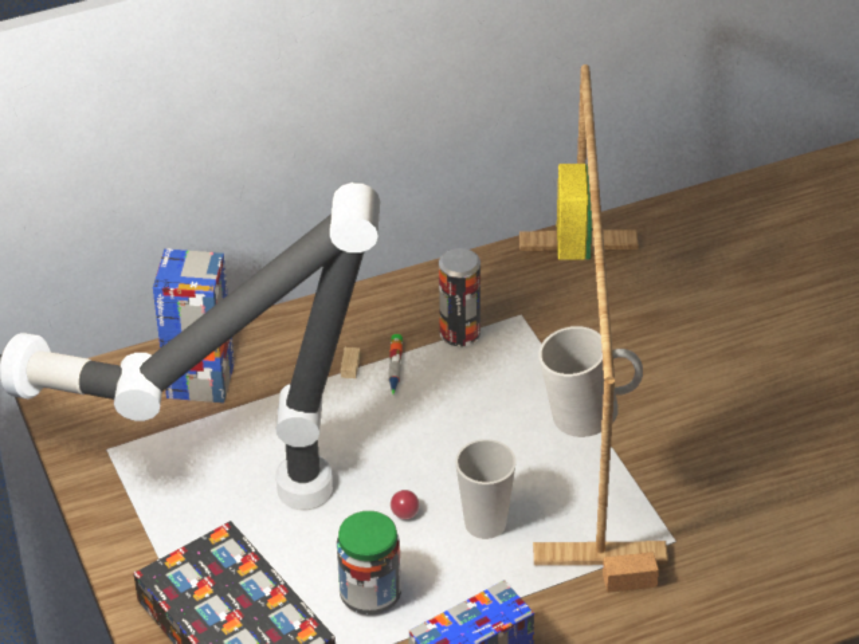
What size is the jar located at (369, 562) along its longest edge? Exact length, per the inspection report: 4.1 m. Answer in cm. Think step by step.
4.1 m can't be right, so I'll go by the picture.
Depth ≈ 289.9 cm
Edge pixels: (369, 510), (369, 613)
Apparent span = 613 - 510 = 103 px
Focal length ≈ 2490 px
True span = depth × apparent span / focal length = 289.9 × 103 / 2490 = 12.0 cm
